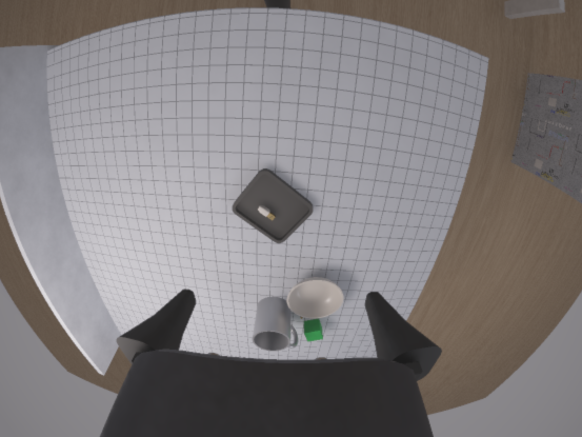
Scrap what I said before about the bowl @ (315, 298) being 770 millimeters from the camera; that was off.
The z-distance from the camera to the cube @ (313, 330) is 515 millimeters.
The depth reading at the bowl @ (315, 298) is 503 millimeters.
